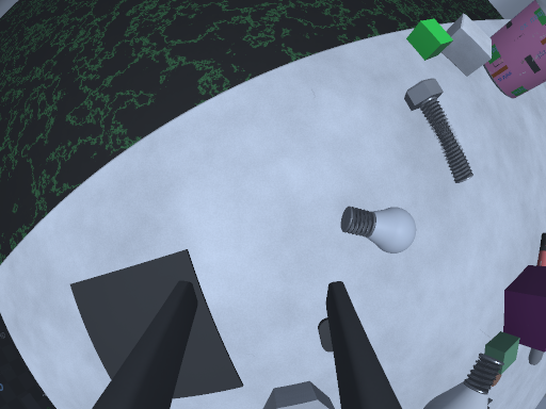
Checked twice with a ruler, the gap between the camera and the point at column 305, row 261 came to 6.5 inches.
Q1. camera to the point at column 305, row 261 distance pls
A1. From what you told me, 6.5 inches.

